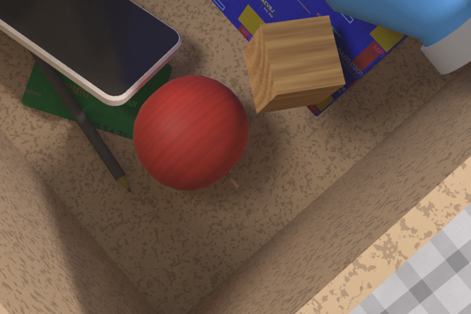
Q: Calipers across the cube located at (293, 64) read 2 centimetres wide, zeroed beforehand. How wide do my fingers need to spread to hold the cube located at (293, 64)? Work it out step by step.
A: True size = 2.0 cm (as stated)
Answer: 2.0 cm
